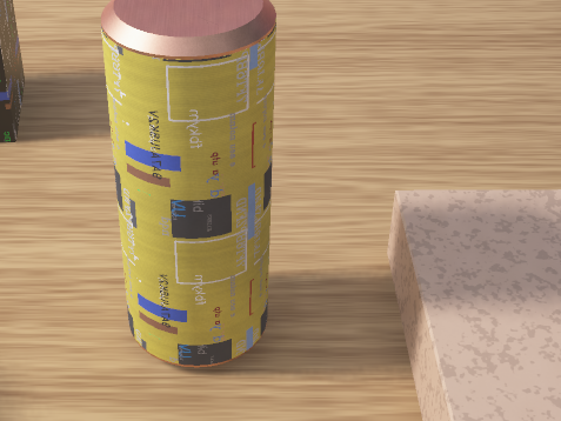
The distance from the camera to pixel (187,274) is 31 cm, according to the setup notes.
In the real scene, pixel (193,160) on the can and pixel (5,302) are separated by 13 cm, point to point.
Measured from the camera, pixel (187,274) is 31 cm away.
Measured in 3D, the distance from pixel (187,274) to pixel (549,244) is 14 cm.
